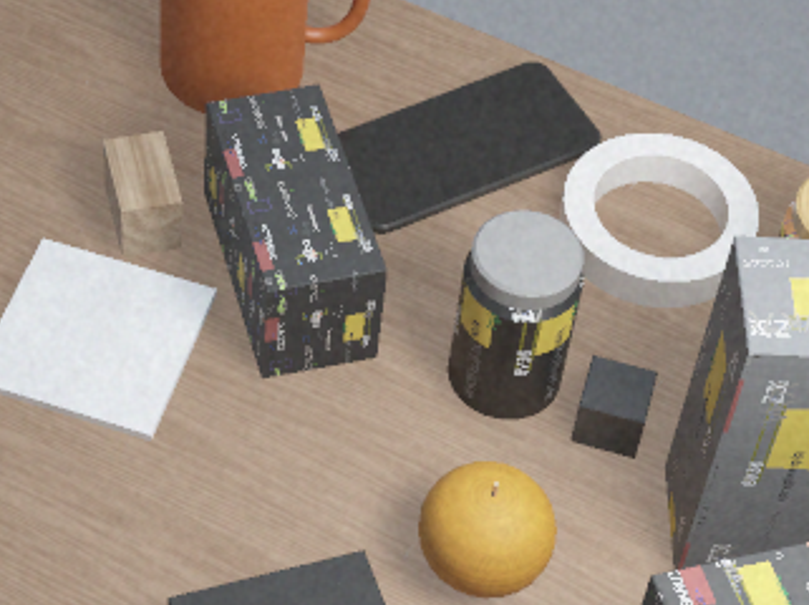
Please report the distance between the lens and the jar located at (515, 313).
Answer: approximately 1191 millimeters
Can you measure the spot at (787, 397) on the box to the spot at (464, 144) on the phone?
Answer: approximately 346 millimeters
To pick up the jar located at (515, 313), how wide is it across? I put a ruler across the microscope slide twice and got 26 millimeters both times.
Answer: approximately 59 millimeters
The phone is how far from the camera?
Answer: approximately 1380 millimeters
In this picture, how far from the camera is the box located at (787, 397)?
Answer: approximately 1074 millimeters
